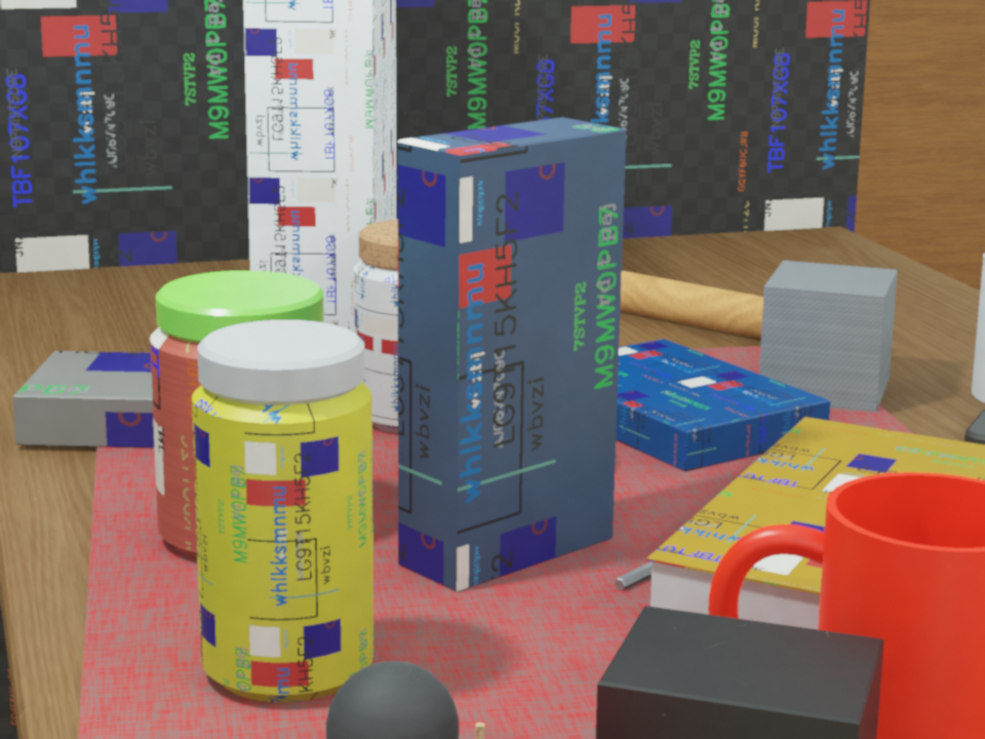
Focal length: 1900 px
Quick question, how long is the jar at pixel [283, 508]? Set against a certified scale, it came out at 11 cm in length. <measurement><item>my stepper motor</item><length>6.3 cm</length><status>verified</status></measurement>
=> It's 11 cm long.
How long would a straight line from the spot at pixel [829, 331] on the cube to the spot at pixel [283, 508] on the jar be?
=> 35.6 cm
